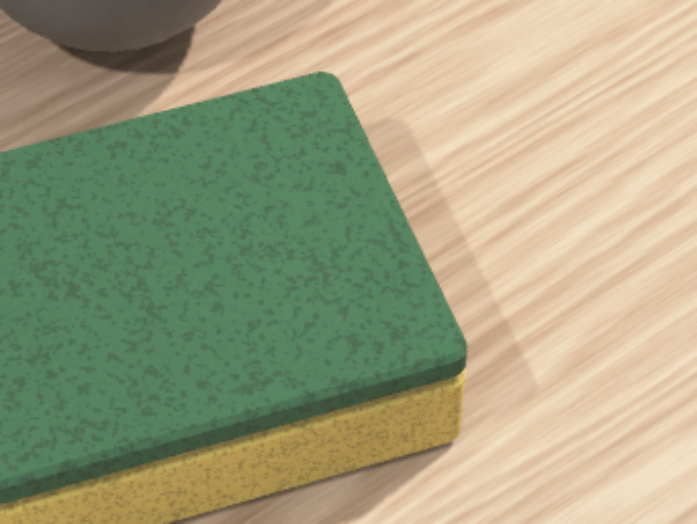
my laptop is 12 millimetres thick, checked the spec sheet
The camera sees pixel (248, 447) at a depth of 386 millimetres.
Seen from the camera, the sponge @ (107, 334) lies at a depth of 389 millimetres.
